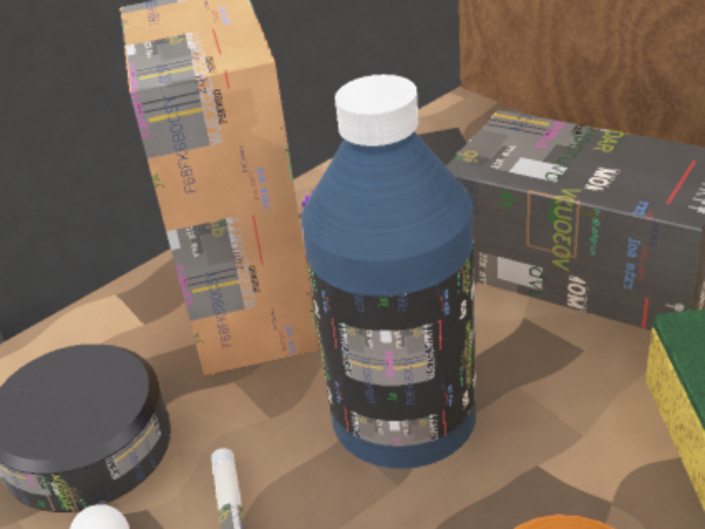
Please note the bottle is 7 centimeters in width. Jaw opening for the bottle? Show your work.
Real size: about 7.0 cm (your figure)
Answer: 7.0 cm
